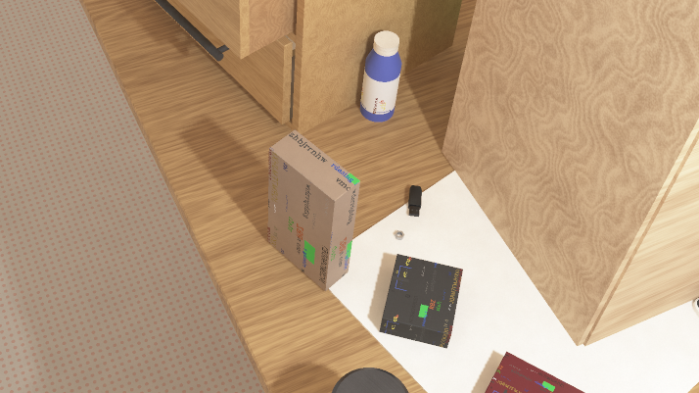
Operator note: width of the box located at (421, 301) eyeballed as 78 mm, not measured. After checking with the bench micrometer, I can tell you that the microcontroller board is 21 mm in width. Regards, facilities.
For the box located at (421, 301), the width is 73 mm.
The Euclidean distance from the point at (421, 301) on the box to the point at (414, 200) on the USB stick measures 151 mm.
